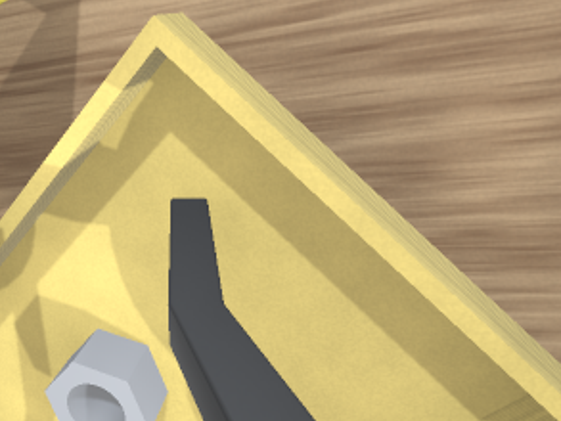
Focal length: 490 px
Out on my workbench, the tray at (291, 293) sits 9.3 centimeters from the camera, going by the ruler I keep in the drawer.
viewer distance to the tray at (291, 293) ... 9.3 centimeters.
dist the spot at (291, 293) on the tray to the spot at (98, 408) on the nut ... 5.1 centimeters.
